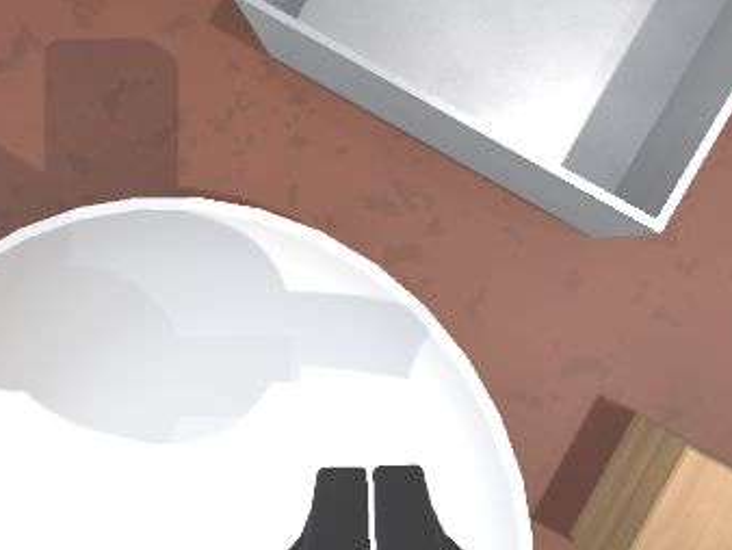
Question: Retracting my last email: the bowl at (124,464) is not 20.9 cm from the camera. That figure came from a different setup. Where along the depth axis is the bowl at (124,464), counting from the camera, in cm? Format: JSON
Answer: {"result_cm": 23.6}

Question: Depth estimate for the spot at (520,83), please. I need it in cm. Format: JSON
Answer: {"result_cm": 22.9}

